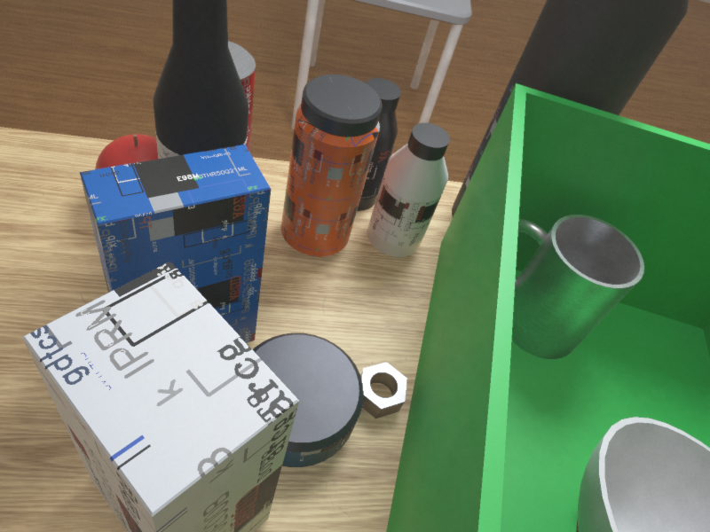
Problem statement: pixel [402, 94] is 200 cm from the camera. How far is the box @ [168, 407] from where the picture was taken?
20.6 cm.
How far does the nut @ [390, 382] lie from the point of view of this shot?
41 cm.
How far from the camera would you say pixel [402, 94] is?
200 cm.
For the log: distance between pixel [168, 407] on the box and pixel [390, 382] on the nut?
22.8 cm.
